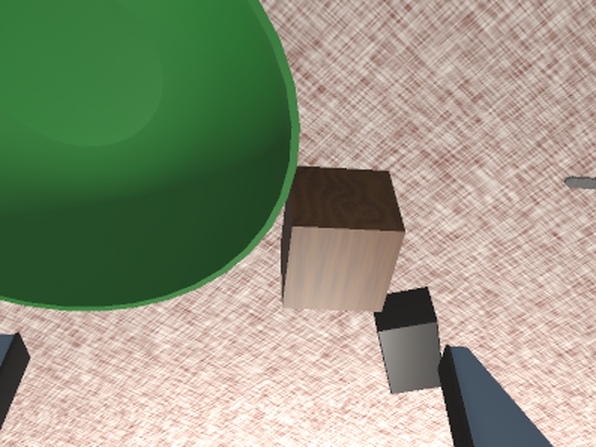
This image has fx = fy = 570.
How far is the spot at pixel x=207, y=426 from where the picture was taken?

43.4 cm

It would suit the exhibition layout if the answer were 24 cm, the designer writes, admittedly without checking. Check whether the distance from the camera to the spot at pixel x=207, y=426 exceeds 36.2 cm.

yes

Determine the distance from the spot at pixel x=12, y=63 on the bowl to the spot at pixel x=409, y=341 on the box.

24.5 cm

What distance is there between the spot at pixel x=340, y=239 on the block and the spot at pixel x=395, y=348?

11.4 cm

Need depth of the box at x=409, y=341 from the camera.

32.9 cm

